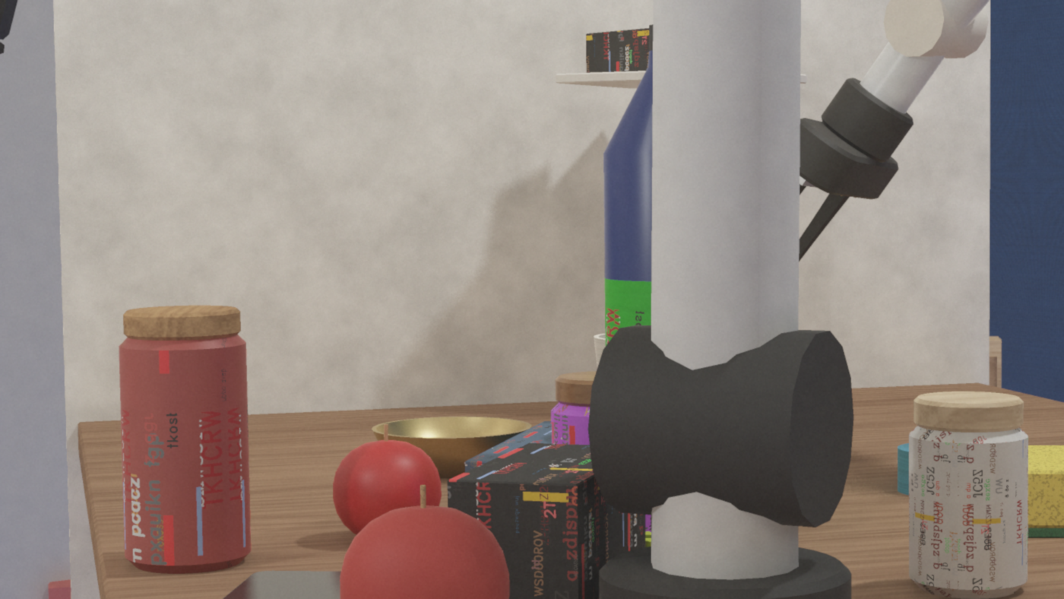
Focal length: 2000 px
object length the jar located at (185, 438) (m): 0.15
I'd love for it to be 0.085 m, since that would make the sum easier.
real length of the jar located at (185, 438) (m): 0.15
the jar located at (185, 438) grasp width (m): 0.07
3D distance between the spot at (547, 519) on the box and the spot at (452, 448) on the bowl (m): 0.452
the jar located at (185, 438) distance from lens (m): 1.11
